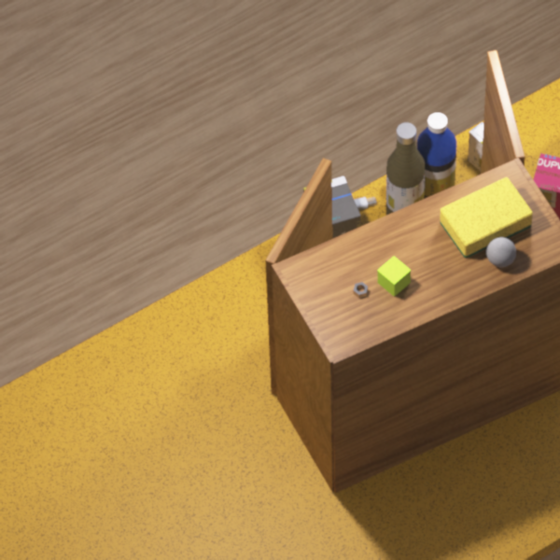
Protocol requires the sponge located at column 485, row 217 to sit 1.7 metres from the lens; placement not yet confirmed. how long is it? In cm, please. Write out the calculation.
Depth ≈ 478.0 cm
Edge pixels: (449, 235), (523, 199)
Size in pixels = √((523 - 449)² + (235 - 199)²) = 82 px
Focal length ≈ 3290 px
True size = depth · size in pixels / focal length = 478.0 · 82 / 3290 = 11.9 cm
